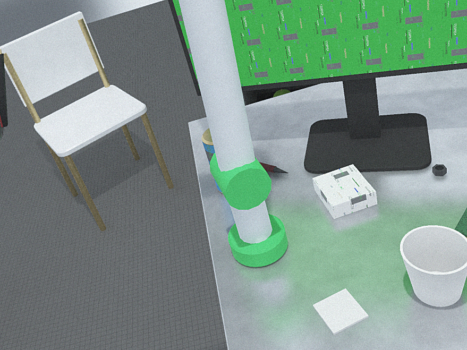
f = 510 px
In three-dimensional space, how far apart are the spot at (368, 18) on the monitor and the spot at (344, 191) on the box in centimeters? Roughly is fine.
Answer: 28 centimeters
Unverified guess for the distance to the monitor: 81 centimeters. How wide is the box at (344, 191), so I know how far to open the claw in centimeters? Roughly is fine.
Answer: 8 centimeters
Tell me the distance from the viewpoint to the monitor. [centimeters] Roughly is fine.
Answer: 83 centimeters
